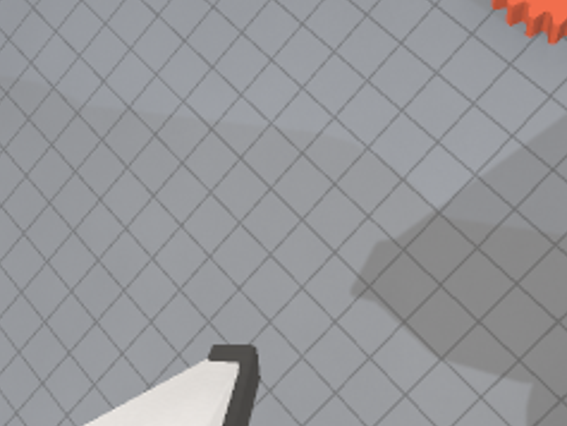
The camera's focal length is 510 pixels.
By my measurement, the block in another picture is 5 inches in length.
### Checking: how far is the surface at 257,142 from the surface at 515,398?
3.3 inches

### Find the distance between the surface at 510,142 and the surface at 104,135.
4 inches

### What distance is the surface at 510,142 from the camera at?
4.2 inches

